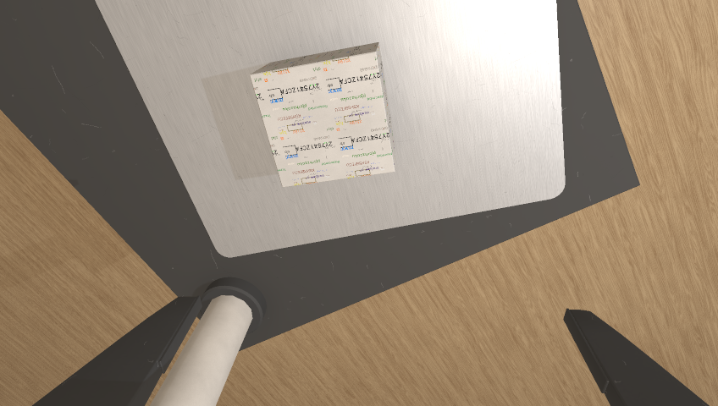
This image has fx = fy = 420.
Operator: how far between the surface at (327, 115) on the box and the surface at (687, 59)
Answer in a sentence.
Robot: In the real scene, the surface at (327, 115) on the box and the surface at (687, 59) are separated by 134 centimeters, point to point.
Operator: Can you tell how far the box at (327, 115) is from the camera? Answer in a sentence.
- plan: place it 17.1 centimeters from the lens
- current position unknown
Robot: Along the camera's viewing axis, the box at (327, 115) is 38.6 centimeters out.
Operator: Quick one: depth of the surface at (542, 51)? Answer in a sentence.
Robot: The surface at (542, 51) has a depth from the camera of 41.3 centimeters.
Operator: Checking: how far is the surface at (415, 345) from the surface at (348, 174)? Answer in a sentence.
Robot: Measured point to point, the surface at (415, 345) and the surface at (348, 174) are 157.5 centimeters apart.
